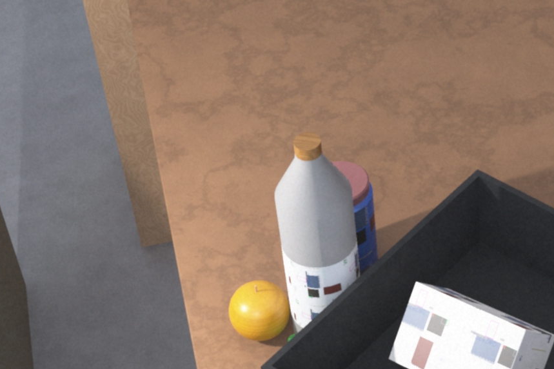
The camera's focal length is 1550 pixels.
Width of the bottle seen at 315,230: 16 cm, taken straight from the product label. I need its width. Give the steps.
Real size ≈ 16.0 cm, as given
No estimate is needed, so the answer is 16.0 cm.
